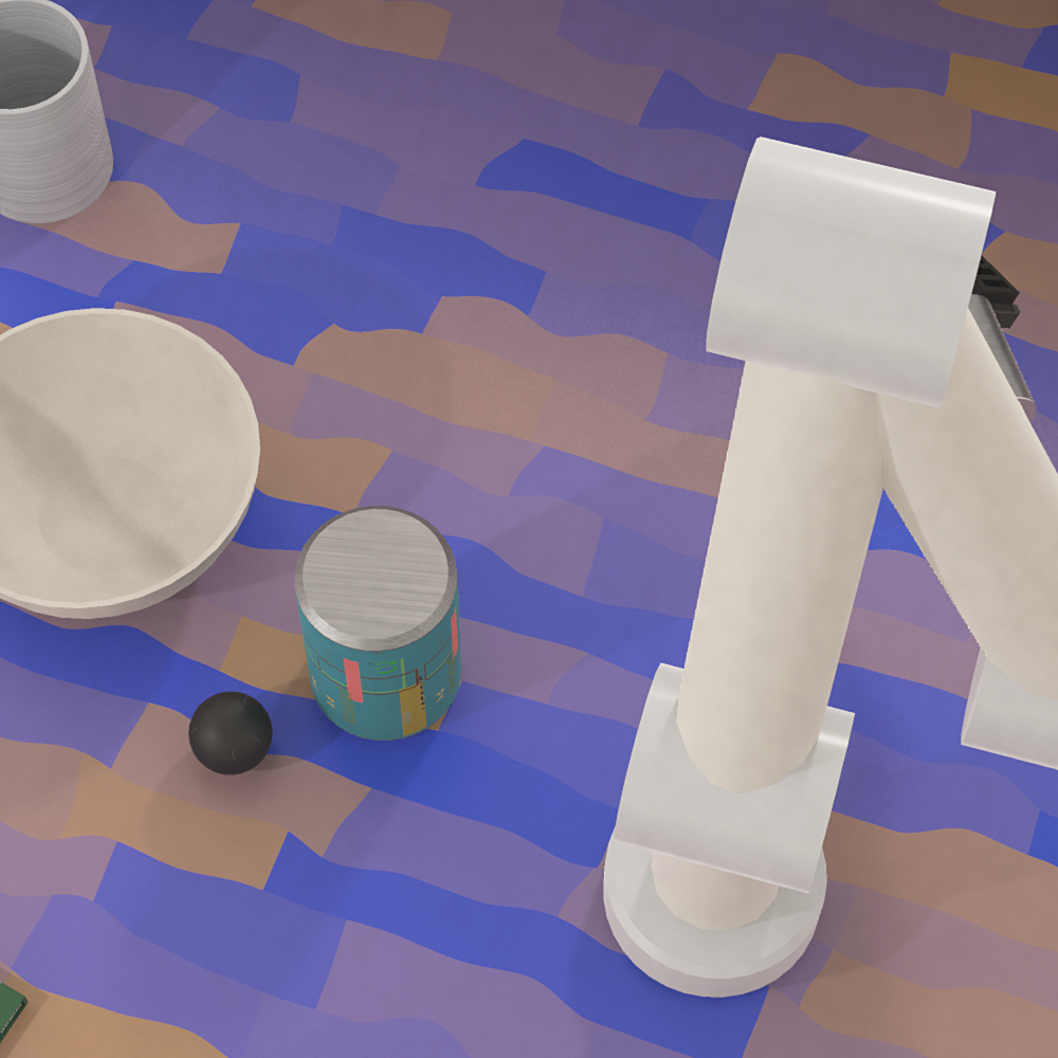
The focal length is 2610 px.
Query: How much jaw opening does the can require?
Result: 7.2 cm.
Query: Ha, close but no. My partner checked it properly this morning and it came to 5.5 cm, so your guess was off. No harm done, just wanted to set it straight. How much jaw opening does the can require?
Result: 5.5 cm.
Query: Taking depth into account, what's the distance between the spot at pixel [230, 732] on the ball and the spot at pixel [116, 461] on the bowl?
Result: 13.9 cm.
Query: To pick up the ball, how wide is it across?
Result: 3 cm.
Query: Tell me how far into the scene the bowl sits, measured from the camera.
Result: 102 cm.
